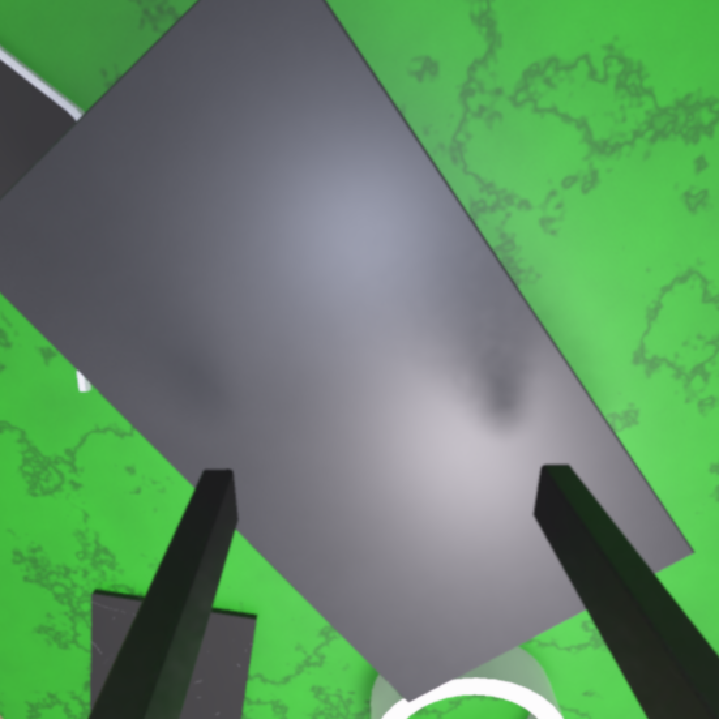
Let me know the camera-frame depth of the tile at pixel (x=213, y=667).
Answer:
About 24.6 cm.
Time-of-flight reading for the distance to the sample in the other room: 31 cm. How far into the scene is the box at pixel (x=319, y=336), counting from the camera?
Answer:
The box at pixel (x=319, y=336) sits about 12.7 cm away.
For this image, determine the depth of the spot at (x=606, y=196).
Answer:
Roughly 17.6 cm from the viewpoint.
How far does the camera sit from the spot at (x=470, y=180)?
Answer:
Estimated at 17.5 cm.
